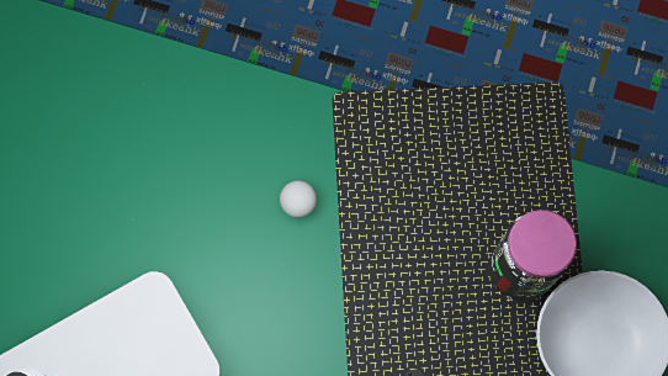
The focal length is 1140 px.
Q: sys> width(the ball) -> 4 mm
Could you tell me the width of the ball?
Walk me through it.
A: 4 mm can't be right, so I'll go by the picture.
Depth: about 129.9 cm
Edges: (285, 186), (310, 211)
Size in the image = sqrt((310 - 285)^2 + (211 - 186)^2) = 35 px
True size = depth * size in the image / focal length = 129.9 * 35 / 1140 = 4.0 cm
